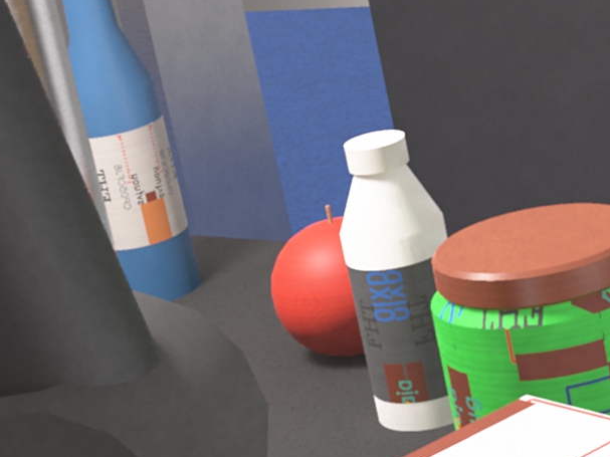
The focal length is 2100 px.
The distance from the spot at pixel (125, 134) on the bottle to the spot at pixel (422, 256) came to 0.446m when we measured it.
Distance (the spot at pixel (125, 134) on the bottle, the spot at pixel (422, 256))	0.446m.
